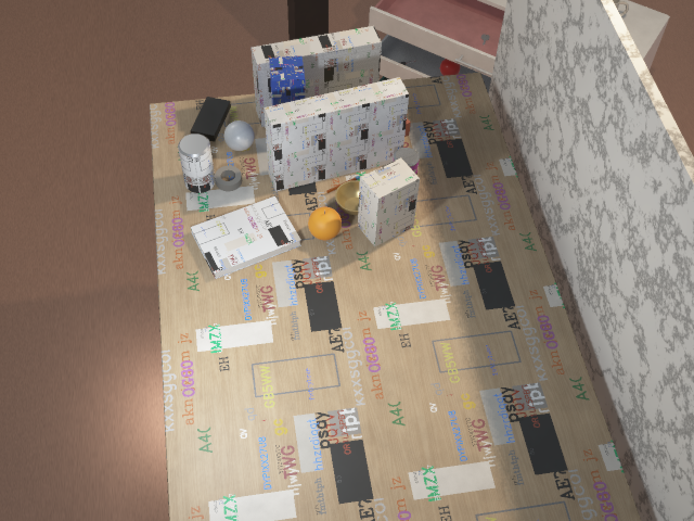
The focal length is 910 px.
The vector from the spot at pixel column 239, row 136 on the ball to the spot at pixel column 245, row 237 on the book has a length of 25 cm.
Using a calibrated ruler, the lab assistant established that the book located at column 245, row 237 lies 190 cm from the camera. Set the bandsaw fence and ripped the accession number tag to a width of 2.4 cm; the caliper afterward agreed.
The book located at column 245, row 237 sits 190 cm from the camera.
